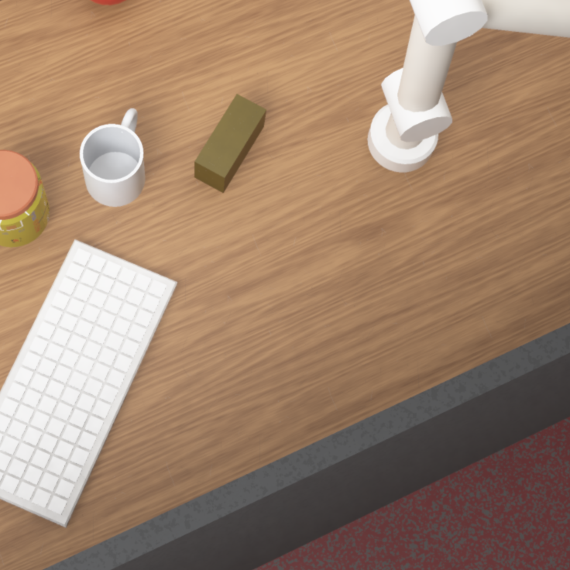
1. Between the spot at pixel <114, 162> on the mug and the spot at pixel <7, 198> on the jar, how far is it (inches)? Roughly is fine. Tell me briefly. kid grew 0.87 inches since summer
7 inches
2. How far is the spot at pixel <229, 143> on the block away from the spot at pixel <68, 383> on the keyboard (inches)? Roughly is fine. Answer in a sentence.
It's about 13 inches.
